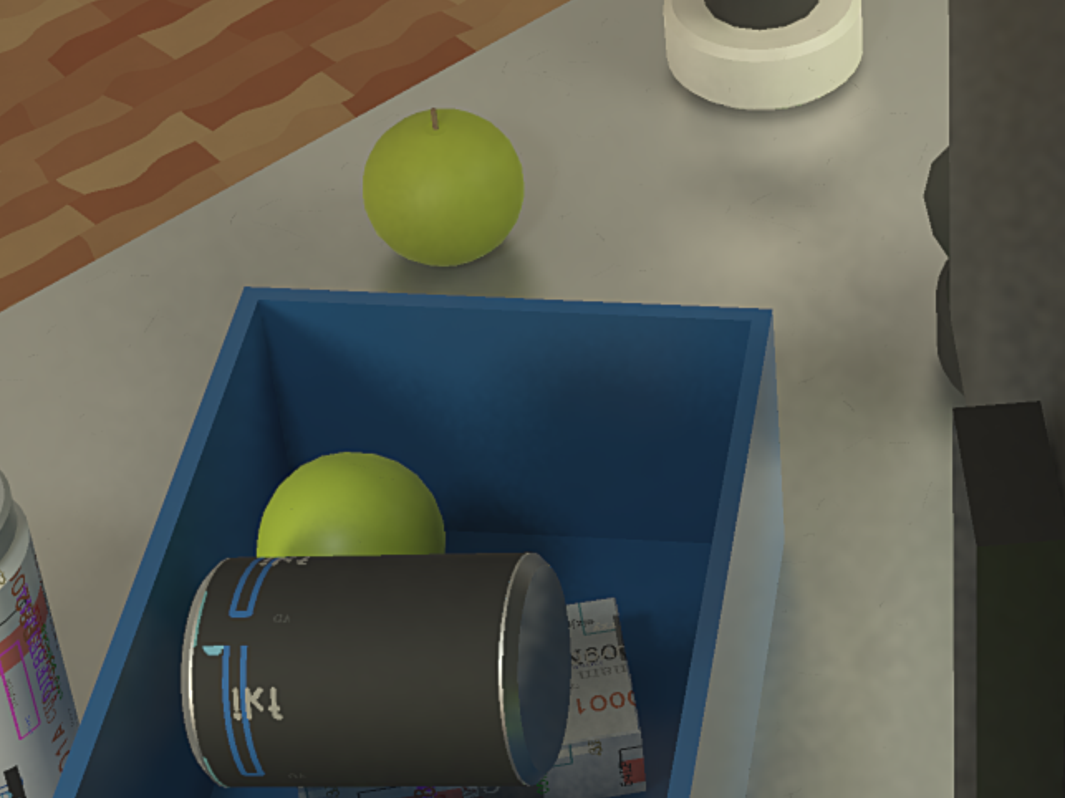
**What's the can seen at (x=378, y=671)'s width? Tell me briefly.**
The can seen at (x=378, y=671): about 72 mm.

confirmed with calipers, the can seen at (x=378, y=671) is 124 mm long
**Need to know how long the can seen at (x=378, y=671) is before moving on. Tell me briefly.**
I'll go with the given 124 mm.

